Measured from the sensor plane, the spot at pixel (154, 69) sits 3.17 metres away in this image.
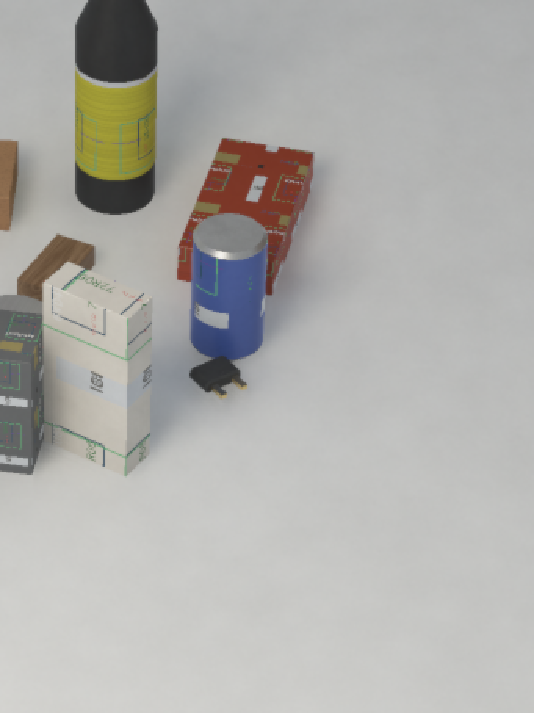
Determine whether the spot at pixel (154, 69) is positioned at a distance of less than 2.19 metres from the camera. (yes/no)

no

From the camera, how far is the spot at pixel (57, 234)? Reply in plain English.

Measured from the camera, the spot at pixel (57, 234) is 3.18 metres away.

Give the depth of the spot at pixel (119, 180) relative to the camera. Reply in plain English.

Seen from the camera, the spot at pixel (119, 180) lies at a depth of 3.22 metres.

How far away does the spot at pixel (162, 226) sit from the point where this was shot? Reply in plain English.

The spot at pixel (162, 226) is at a depth of 3.23 metres.

